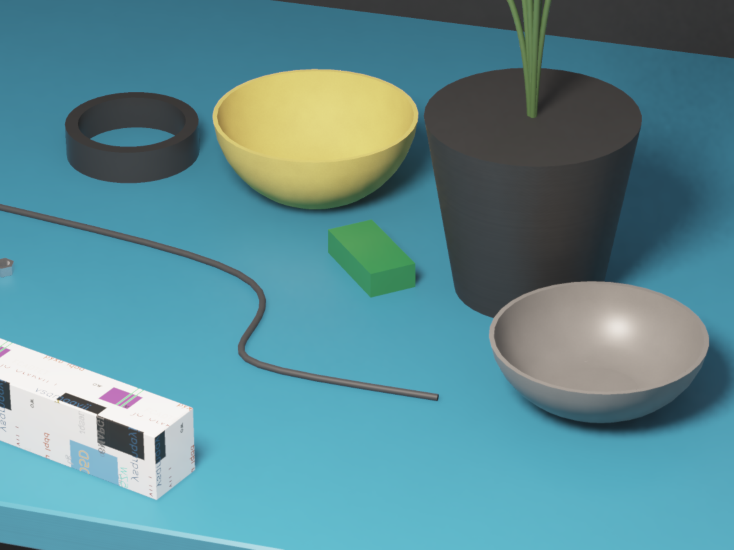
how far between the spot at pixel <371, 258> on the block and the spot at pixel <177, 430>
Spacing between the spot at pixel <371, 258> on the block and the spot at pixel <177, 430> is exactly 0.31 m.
0.31 m

